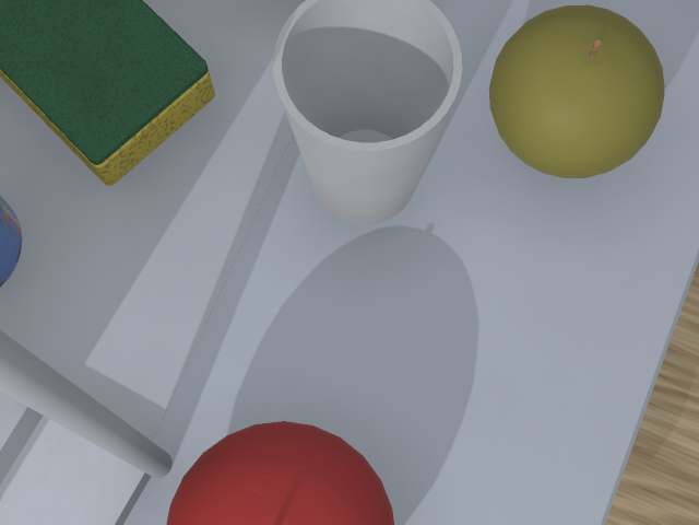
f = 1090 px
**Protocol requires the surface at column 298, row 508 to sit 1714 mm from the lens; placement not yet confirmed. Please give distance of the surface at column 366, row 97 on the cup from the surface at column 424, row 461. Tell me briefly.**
The distance is about 151 mm.

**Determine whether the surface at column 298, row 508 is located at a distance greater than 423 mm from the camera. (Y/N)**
N

